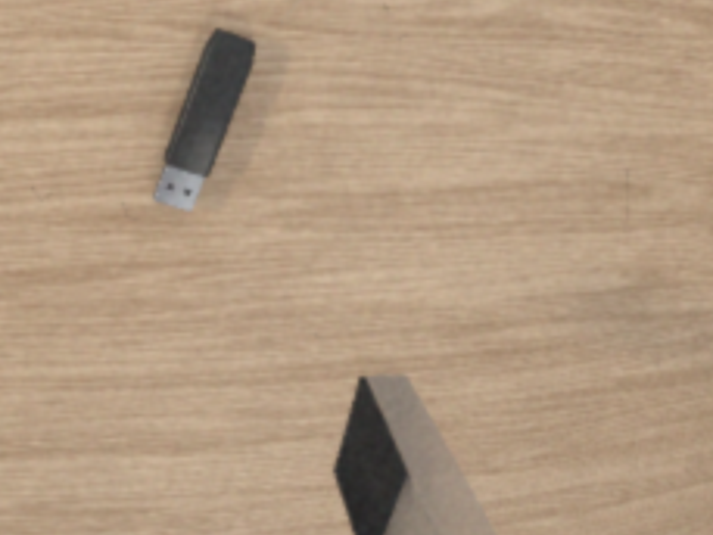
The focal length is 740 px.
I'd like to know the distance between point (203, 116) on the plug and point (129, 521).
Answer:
About 16.8 cm
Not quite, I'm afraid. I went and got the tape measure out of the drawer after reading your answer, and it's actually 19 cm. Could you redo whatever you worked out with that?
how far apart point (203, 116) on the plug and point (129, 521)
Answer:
19 cm
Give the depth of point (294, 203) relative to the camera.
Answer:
About 25.8 cm
